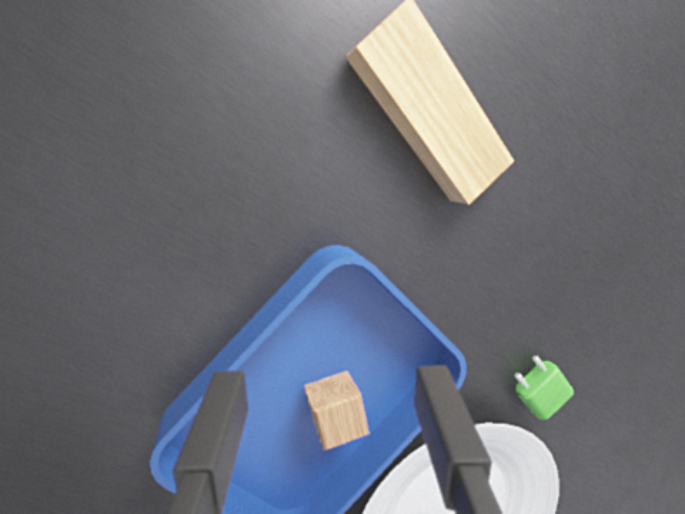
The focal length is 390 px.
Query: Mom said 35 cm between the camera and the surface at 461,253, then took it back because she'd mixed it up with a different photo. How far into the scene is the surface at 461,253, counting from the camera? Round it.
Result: 27 cm
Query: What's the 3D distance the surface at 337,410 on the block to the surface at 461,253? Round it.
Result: 13 cm
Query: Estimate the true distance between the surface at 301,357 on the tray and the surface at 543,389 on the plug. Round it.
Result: 19 cm
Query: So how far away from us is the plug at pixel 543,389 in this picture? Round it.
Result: 30 cm
